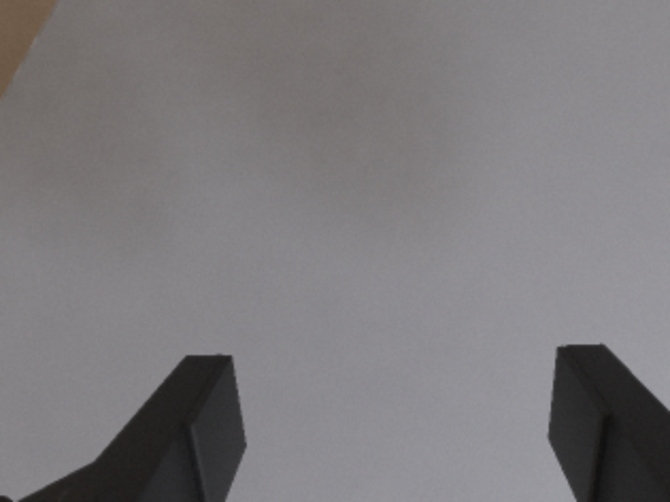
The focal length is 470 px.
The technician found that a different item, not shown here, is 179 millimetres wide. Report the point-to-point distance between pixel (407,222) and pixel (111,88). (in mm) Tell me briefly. Somewhere around 91 millimetres.
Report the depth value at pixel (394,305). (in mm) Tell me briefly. Maybe 151 millimetres.
